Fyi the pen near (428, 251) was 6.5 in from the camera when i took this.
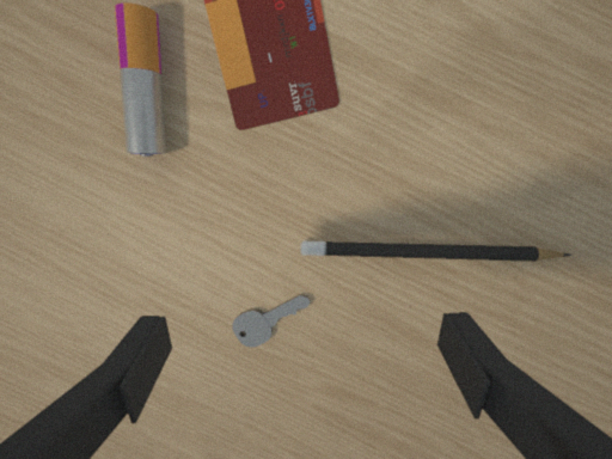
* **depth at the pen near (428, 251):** 6.5 in
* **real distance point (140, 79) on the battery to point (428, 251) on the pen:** 6.3 in
